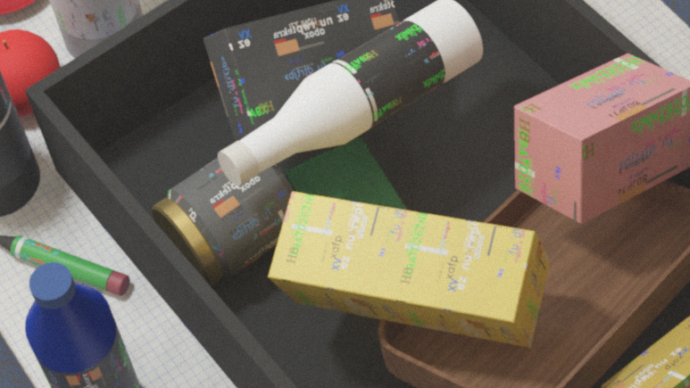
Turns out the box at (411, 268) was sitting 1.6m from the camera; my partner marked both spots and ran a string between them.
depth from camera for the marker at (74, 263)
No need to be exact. 1.82m.
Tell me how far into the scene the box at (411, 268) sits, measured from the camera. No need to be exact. 1.6m.
